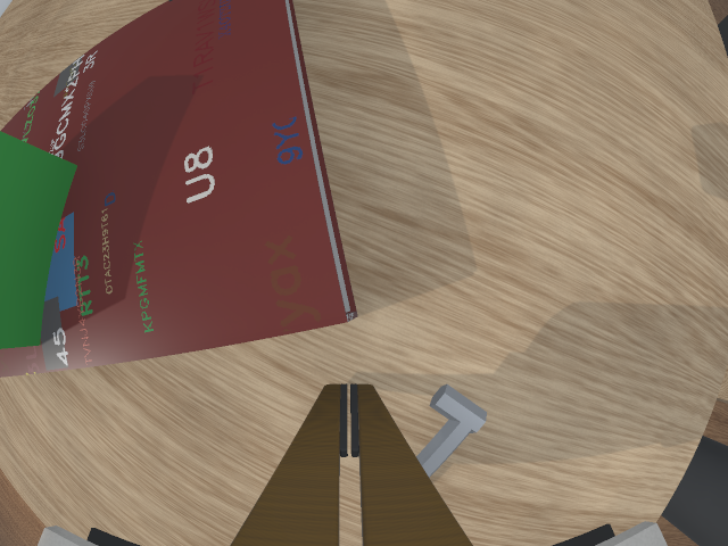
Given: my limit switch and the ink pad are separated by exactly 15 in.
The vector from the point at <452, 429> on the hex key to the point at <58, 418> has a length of 8.4 in.
